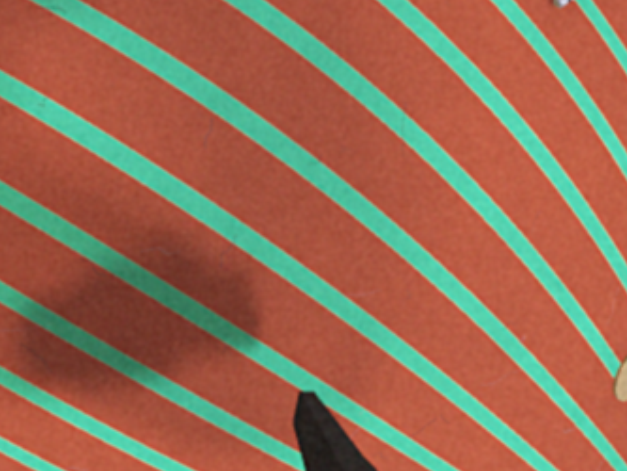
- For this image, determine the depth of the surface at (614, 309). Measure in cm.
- 19cm.
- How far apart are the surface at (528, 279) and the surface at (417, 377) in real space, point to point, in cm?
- 5cm.
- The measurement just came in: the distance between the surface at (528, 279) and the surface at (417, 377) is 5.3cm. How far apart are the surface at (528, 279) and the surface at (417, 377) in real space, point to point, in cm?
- 5.3cm.
